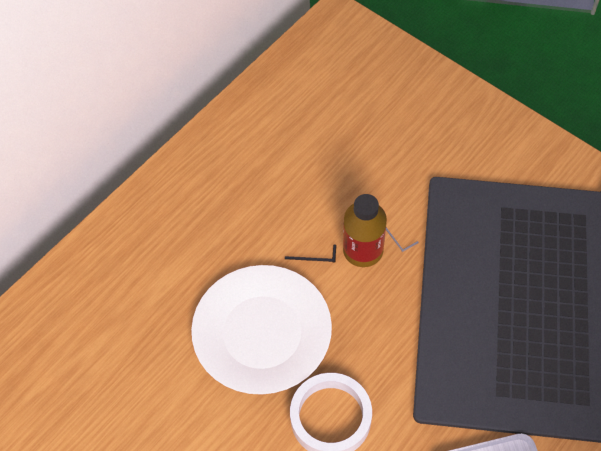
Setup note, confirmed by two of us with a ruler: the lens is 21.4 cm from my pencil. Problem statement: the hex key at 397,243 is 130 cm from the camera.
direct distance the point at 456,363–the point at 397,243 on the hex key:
18.1 cm
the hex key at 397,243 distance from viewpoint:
130 cm
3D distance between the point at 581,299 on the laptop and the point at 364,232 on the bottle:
28.6 cm
